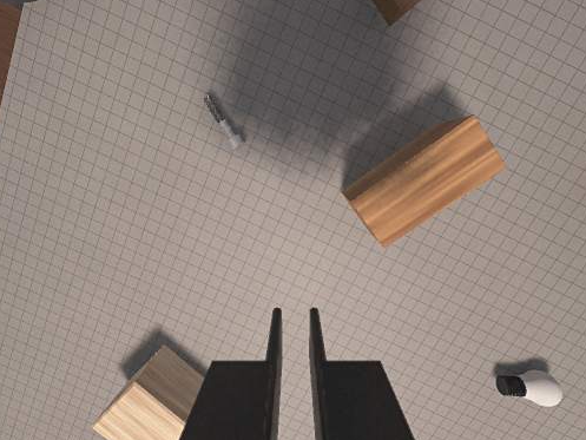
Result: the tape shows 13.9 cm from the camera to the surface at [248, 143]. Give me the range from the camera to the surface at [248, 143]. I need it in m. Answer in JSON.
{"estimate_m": 0.139}

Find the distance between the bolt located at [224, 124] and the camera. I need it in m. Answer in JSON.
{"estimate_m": 0.131}

